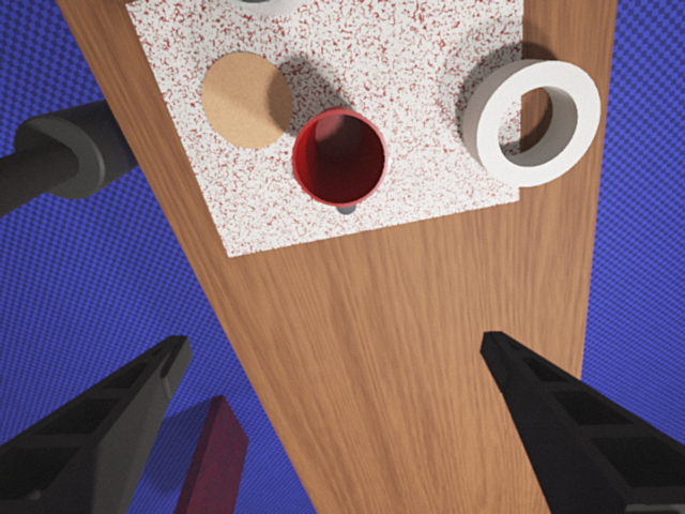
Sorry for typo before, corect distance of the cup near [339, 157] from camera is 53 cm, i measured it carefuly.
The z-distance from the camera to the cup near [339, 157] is 53 cm.
